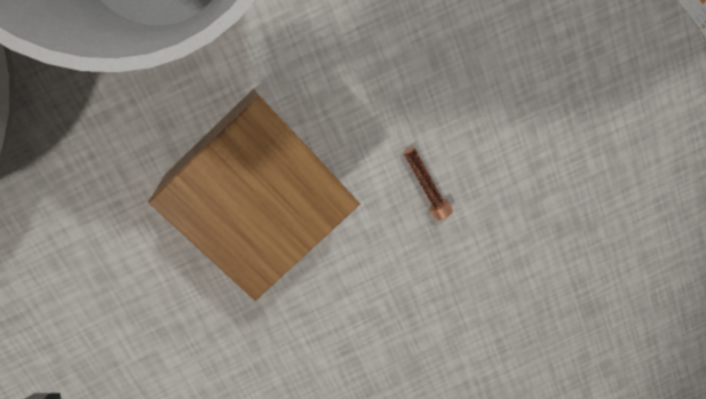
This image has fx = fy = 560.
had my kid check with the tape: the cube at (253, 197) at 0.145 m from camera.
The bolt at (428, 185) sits 0.191 m from the camera.
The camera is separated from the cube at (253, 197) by 0.145 m.
